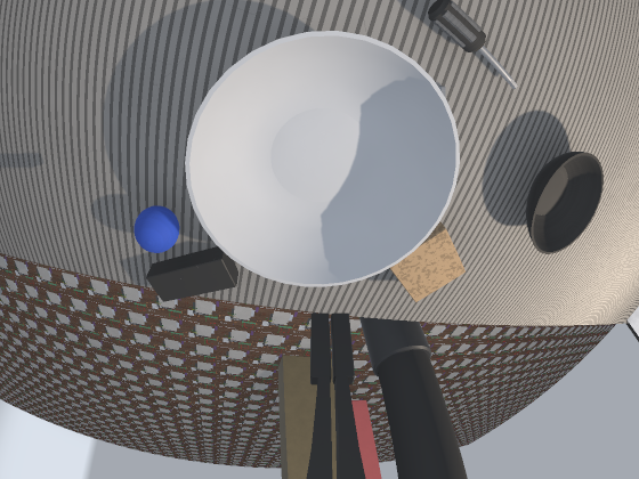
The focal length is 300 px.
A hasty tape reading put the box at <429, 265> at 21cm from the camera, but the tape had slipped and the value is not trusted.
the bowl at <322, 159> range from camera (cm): 22.3
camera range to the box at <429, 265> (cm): 26
